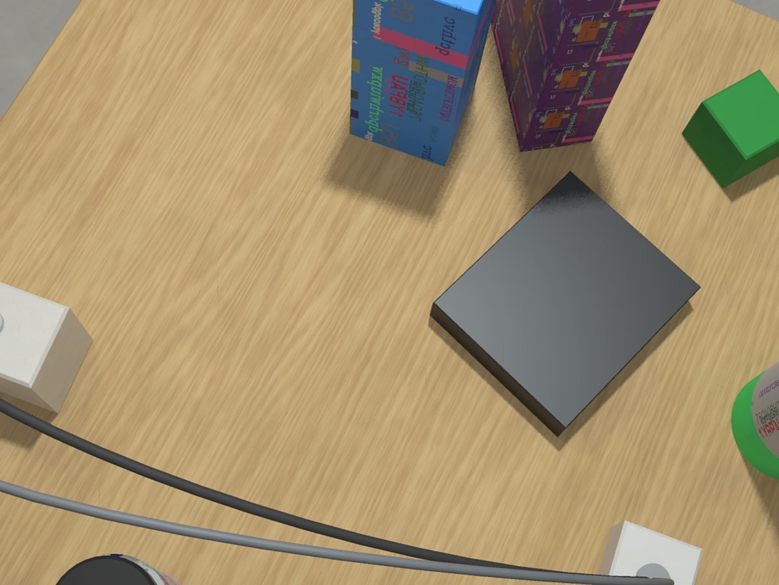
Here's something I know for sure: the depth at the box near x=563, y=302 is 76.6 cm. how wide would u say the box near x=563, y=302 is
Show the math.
Depth ~ 76.6 cm (as stated)
Opposite edges: (491, 373), (632, 226)
Size in the image = sqrt((632 - 491)**2 + (373 - 226)**2) = 204 px
Focal length ~ 1120 px
Physical size = depth * size in the image / focal length = 76.6 * 204 / 1120 = 14.0 cm
